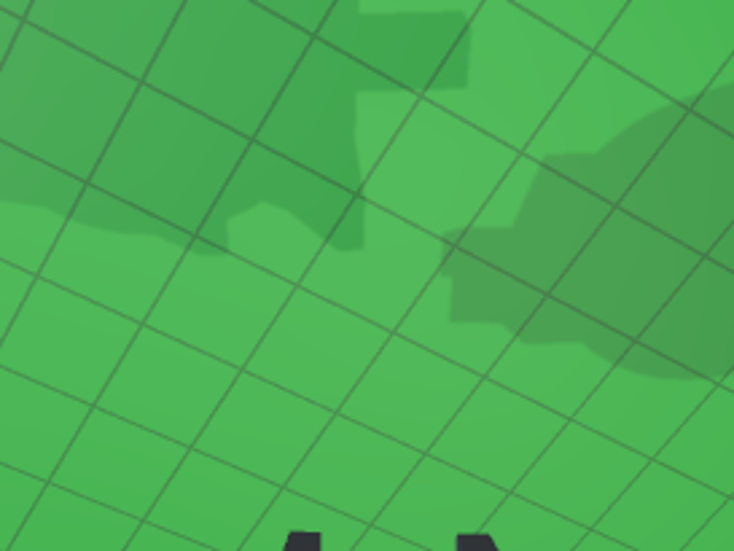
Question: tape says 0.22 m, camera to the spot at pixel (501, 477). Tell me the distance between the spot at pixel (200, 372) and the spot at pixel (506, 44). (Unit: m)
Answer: 0.089

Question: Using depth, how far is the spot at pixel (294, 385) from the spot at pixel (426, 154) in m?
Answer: 0.057

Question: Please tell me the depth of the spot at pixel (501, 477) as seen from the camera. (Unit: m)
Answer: 0.22

